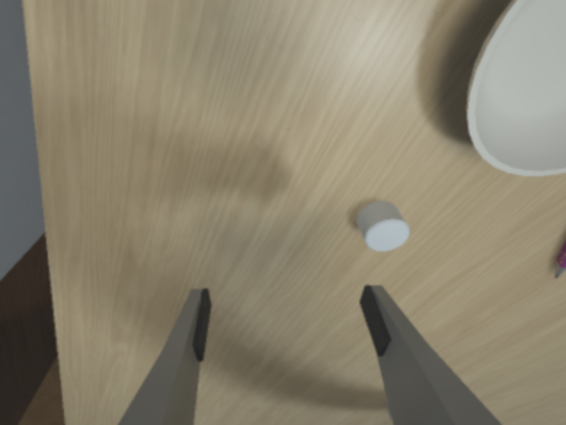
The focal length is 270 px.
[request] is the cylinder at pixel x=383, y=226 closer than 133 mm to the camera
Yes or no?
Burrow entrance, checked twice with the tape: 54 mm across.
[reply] no
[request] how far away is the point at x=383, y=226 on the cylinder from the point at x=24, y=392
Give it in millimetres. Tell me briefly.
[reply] Around 2884 mm, point to point.
